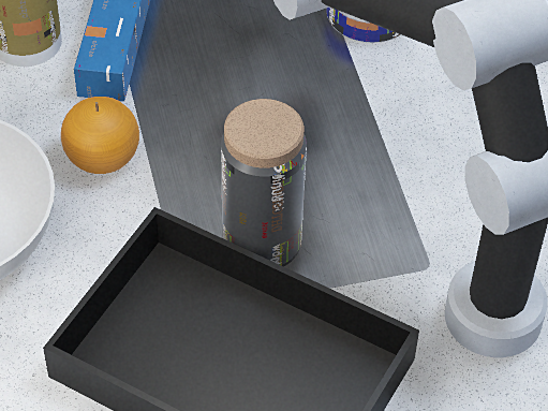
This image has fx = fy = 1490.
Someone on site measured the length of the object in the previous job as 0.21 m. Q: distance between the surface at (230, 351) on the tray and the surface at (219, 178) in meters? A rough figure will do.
0.18 m

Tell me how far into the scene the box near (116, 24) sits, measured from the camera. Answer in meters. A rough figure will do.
1.39 m

